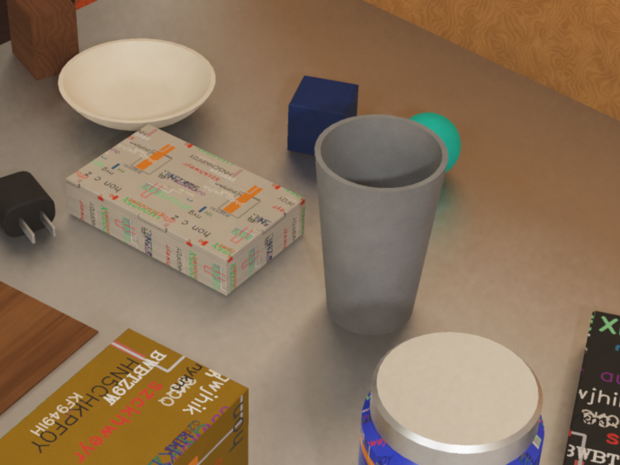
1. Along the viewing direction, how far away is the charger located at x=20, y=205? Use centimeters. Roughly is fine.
~83 cm.
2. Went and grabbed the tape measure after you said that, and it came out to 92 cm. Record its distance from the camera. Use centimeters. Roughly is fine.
92 cm.
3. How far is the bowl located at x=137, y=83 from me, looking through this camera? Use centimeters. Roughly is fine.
~107 cm.
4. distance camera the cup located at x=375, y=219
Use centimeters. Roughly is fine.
~81 cm.
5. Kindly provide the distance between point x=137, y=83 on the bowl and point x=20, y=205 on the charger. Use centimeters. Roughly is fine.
~18 cm.
